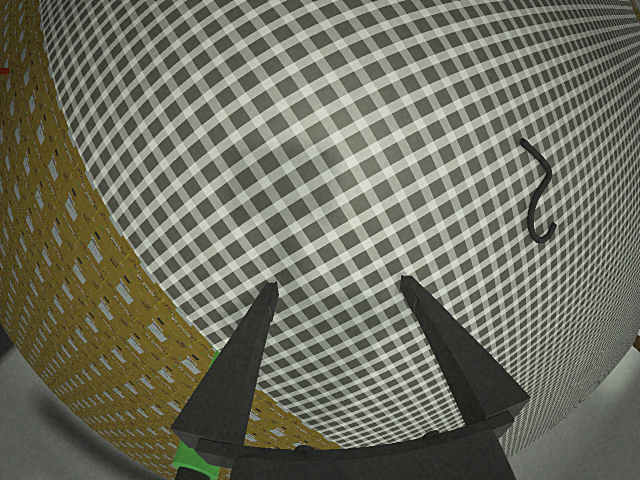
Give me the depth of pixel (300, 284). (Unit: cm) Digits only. 17.1
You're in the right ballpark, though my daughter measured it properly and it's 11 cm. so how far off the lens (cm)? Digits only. 11
